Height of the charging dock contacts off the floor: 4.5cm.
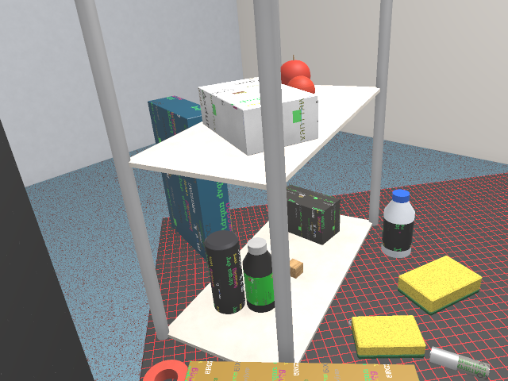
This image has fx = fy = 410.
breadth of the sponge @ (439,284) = 8cm
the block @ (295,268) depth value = 72.8cm
